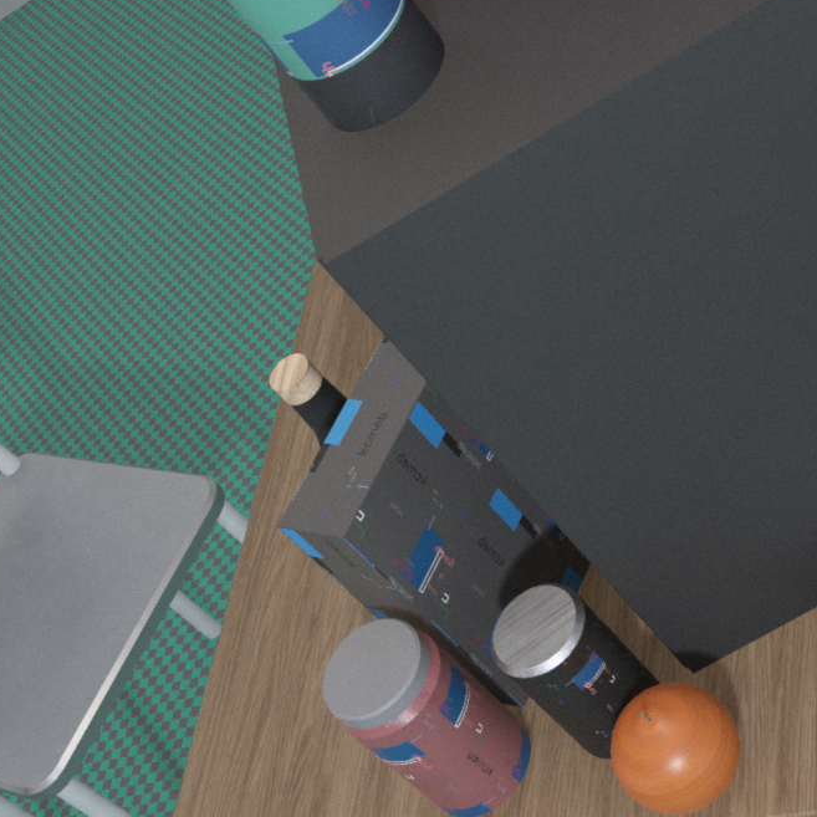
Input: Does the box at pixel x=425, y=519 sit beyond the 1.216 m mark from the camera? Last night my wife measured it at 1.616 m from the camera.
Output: yes
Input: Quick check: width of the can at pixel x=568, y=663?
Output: 0.086 m
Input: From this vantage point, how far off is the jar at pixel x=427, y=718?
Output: The depth is 1.581 m.
